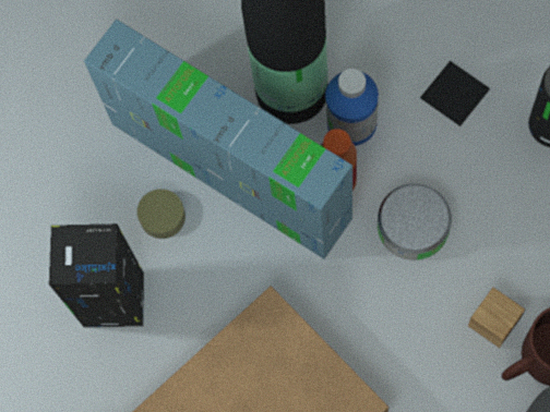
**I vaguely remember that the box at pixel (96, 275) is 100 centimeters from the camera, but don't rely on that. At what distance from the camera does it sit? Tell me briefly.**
Depth: 142 centimeters.

